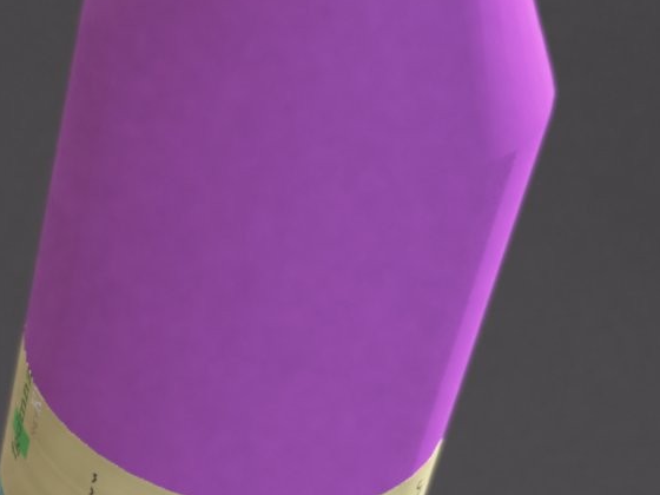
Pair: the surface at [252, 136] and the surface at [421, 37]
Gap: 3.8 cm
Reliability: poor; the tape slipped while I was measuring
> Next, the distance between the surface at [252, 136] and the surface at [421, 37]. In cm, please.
3.3
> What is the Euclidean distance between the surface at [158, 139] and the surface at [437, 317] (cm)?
6.3
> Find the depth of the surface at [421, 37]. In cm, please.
34.9
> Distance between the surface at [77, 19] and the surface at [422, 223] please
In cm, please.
213
